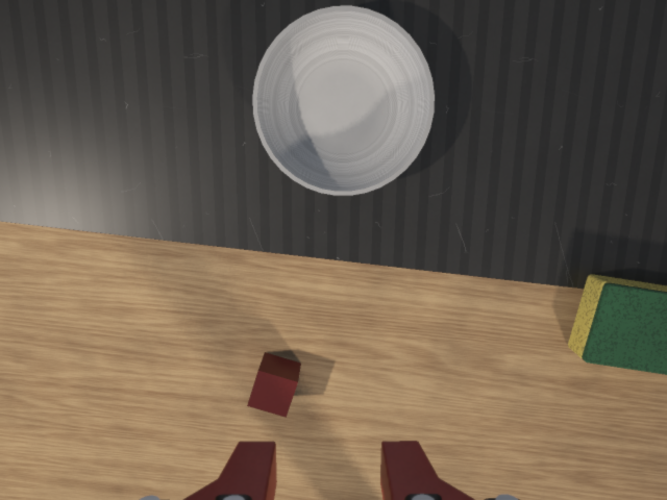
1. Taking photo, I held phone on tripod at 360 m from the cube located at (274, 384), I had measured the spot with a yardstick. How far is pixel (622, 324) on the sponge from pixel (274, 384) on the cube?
270 mm
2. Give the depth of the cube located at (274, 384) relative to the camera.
I think there's been a mix-up: it looks like 363 mm, not 360 m.
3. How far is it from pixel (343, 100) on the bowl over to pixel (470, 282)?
175 mm
